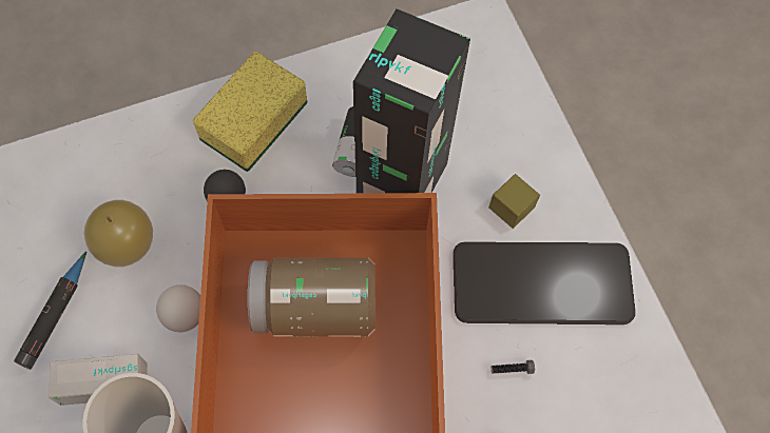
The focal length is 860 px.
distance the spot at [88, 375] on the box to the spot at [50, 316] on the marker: 8 centimetres
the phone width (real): 8 centimetres
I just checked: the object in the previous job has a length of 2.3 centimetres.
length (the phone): 16 centimetres
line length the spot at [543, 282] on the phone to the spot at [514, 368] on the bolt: 9 centimetres
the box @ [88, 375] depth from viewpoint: 75 centimetres
